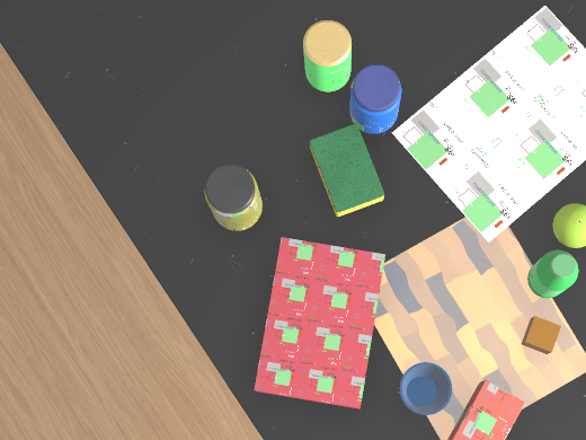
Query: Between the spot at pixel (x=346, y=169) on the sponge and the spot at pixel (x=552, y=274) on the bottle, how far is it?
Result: The straight-line distance between the spot at pixel (x=552, y=274) on the bottle and the spot at pixel (x=346, y=169) on the sponge is 0.32 meters.
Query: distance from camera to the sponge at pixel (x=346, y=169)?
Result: The camera is separated from the sponge at pixel (x=346, y=169) by 1.65 meters.
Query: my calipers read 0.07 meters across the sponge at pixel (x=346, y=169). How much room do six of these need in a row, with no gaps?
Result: That comes to 0.42 meters.
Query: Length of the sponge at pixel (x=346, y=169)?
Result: The true length of the sponge at pixel (x=346, y=169), not its pixel size, is 0.11 meters.
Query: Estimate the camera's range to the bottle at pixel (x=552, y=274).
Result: Relative to the camera, the bottle at pixel (x=552, y=274) sits at a depth of 1.49 meters.
